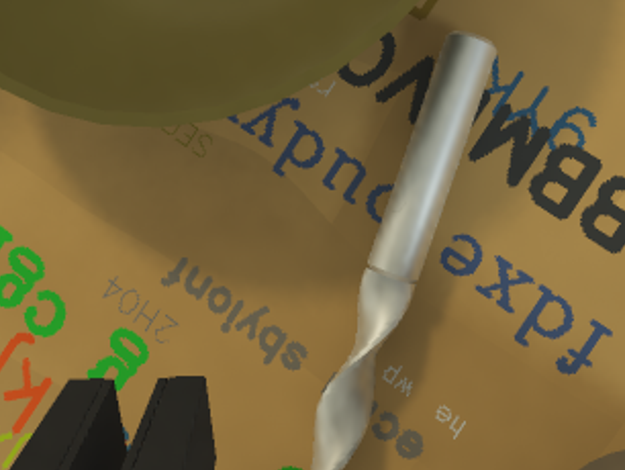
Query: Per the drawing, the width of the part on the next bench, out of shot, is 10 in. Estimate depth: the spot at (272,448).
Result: roughly 7.5 in
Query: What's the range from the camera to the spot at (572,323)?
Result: roughly 6.8 in
